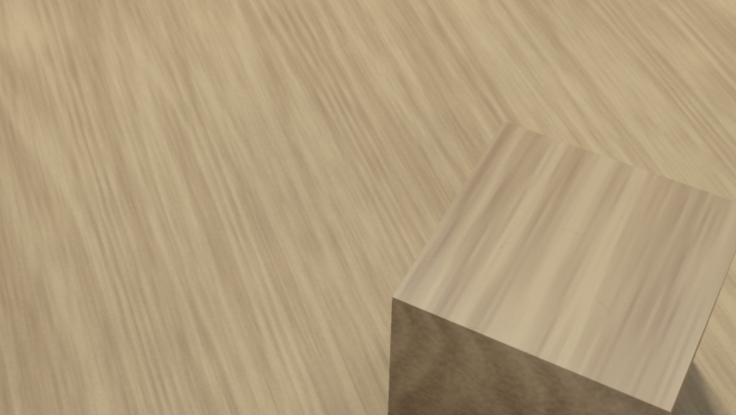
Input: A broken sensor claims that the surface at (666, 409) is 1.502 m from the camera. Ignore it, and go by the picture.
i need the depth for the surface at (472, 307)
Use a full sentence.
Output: The camera sees the surface at (472, 307) at a depth of 0.196 m.
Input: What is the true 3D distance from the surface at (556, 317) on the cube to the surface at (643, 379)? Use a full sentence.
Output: In the real scene, the surface at (556, 317) on the cube and the surface at (643, 379) are separated by 0.018 m, point to point.
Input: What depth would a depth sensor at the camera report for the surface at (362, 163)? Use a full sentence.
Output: Measured from the camera, the surface at (362, 163) is 0.289 m away.
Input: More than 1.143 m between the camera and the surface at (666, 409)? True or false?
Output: false
